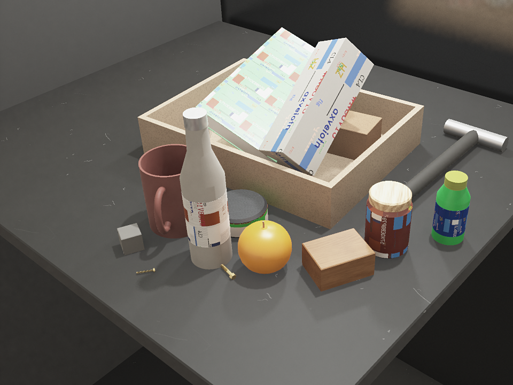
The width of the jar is 6 cm.
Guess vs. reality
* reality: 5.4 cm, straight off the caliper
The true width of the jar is 5.4 cm.
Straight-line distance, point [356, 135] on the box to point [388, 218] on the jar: 23.7 cm.
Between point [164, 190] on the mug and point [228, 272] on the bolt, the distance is 13.4 cm.
